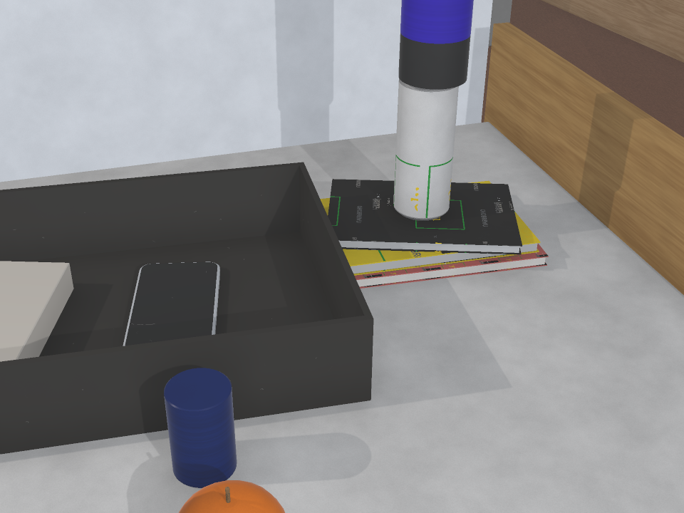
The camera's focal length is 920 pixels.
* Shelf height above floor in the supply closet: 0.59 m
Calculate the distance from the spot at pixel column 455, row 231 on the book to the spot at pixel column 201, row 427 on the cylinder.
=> 0.351 m.
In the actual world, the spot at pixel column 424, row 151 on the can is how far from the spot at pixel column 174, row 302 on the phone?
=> 0.256 m.
